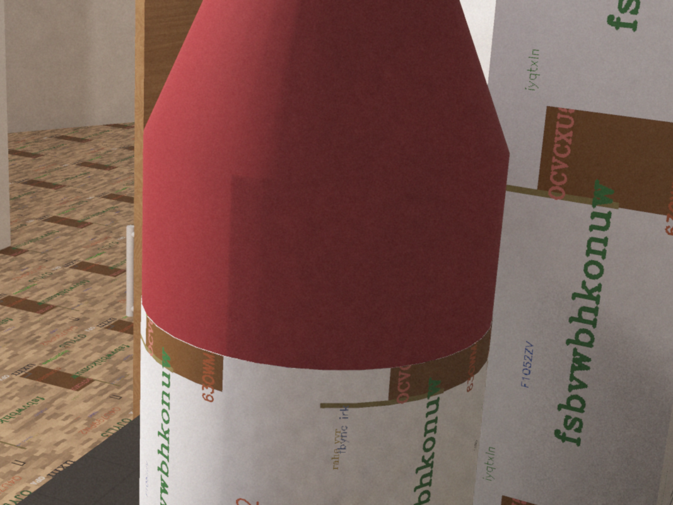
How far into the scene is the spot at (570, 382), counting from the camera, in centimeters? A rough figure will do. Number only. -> 28
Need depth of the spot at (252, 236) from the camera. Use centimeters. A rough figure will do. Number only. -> 21
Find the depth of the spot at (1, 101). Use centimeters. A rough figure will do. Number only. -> 257
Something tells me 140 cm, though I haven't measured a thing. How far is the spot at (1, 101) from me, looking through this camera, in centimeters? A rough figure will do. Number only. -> 257
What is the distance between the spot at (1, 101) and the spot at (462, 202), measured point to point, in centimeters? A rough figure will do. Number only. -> 249
